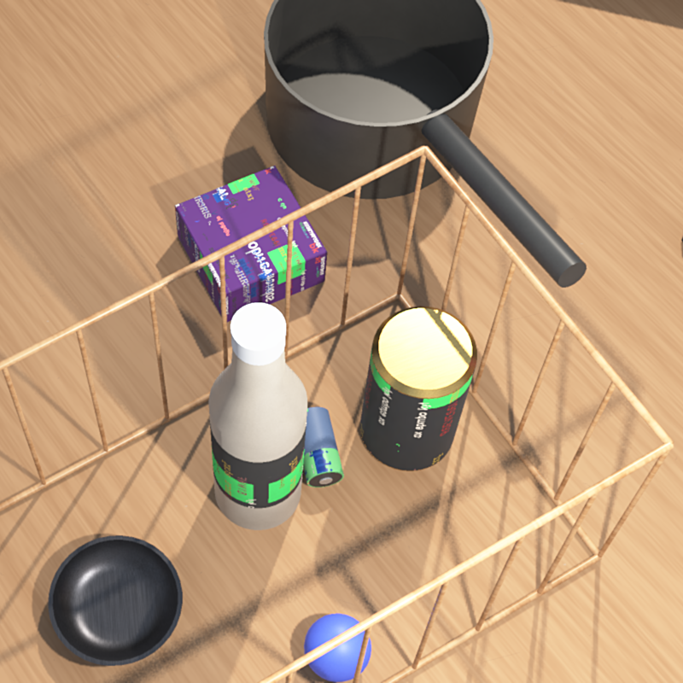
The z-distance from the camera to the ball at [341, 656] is 85.4 cm.
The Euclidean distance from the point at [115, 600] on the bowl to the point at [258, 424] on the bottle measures 18.8 cm.
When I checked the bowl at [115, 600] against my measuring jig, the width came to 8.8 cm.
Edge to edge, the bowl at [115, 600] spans 8.8 cm.
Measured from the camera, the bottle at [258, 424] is 80.7 cm away.
